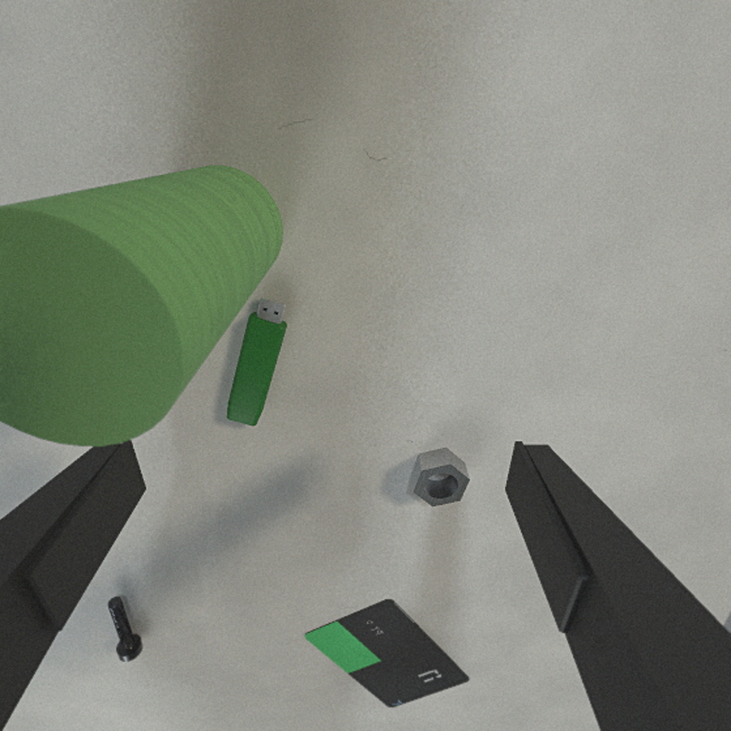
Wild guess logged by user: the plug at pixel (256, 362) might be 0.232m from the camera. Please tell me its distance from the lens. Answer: about 0.148m
